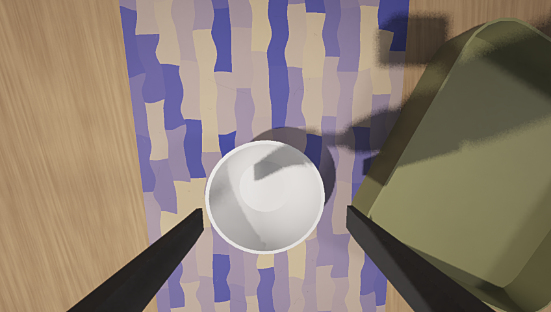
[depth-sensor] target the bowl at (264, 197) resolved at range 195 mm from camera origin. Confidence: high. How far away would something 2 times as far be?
390 mm
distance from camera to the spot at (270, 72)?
181 mm
